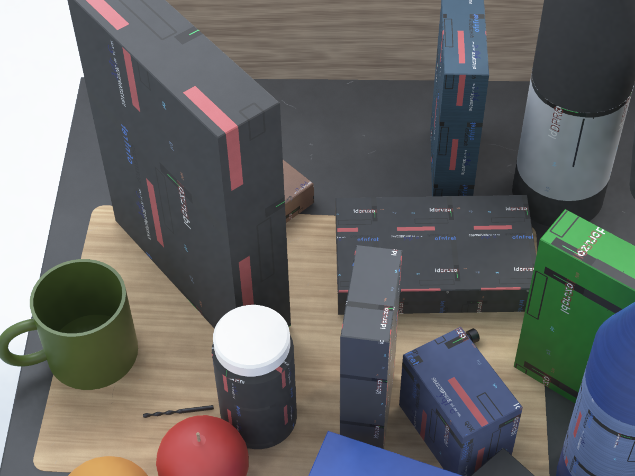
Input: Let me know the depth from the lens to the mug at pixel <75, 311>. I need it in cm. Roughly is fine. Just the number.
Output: 110
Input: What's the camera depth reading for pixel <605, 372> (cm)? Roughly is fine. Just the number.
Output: 85
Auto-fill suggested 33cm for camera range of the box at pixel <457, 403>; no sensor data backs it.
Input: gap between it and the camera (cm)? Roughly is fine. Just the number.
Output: 96
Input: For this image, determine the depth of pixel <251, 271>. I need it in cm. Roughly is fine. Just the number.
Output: 100
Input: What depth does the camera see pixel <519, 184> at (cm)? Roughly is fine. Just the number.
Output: 117
